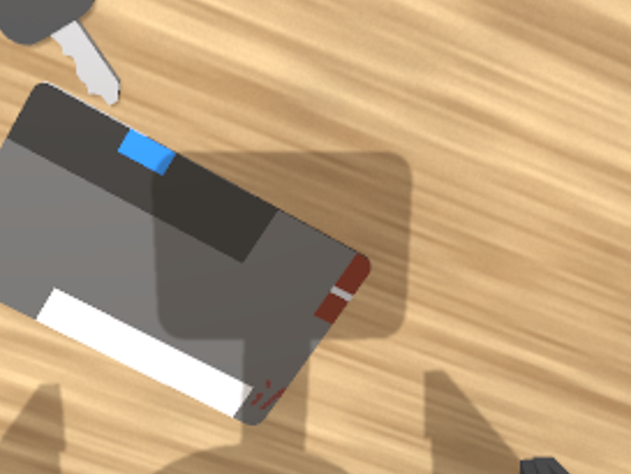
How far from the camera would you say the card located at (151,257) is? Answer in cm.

24.4 cm

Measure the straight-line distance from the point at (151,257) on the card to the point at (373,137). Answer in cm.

5.8 cm

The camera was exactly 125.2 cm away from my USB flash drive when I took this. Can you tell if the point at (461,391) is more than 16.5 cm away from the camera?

yes

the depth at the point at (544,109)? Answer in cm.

23.1 cm

